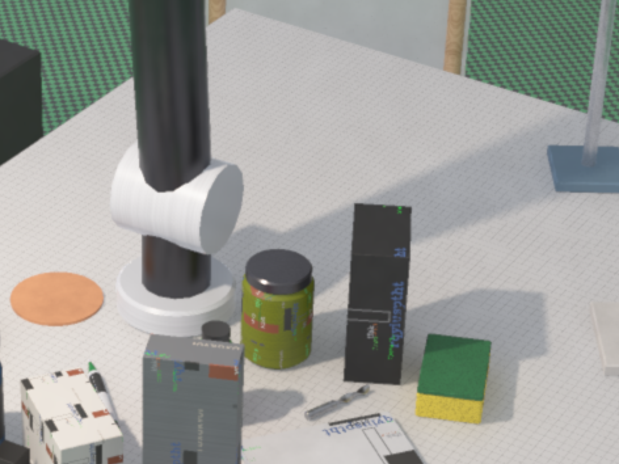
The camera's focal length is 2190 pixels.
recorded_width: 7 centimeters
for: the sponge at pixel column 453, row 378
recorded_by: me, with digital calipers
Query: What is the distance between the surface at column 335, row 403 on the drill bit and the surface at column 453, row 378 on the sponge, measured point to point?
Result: 13 centimeters
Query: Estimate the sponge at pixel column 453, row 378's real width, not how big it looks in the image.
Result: 7 centimeters
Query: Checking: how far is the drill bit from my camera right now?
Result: 236 centimeters
